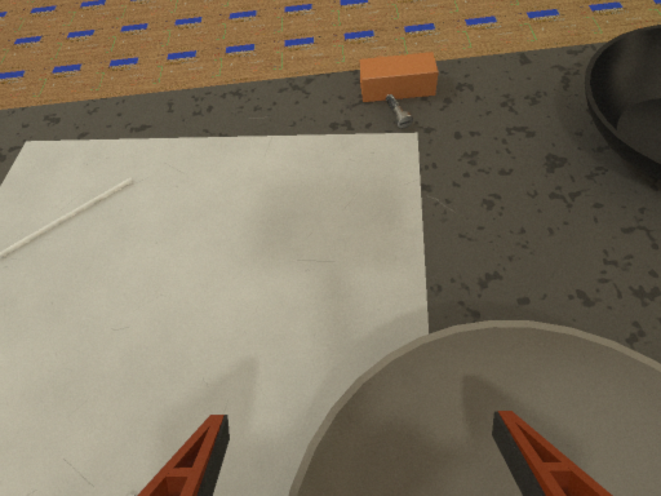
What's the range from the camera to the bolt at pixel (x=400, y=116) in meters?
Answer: 0.3 m.
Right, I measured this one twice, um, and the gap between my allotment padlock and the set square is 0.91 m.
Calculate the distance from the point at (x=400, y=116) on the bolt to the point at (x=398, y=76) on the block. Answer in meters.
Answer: 0.03 m.
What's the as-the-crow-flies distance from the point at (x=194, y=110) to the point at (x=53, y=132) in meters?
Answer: 0.11 m.
